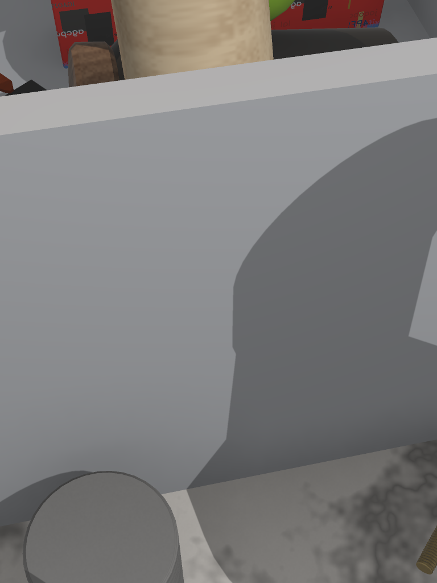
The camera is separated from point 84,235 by 172 mm.
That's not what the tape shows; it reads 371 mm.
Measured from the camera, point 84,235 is 371 mm away.
